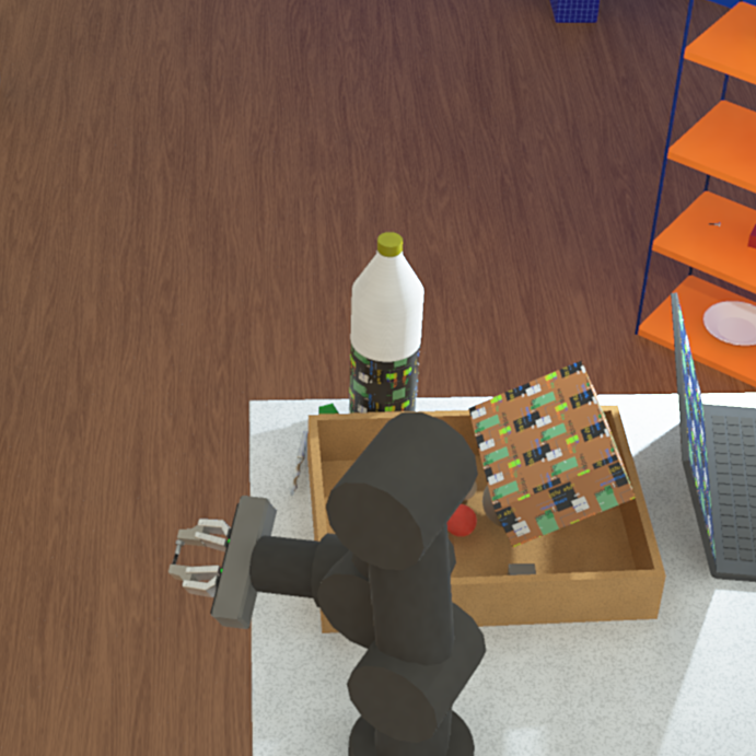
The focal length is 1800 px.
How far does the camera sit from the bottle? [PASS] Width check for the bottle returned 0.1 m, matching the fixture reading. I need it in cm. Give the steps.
Physical size ≈ 10.0 cm, as given
Edge pixels: (351, 322), (420, 324)
Size in pixels = √((420 − 351)² + (324 − 322)²) = 69 px
Depth = focal length × physical size / size in pixels = 1800 × 10.0 / 69 = 260.9 cm
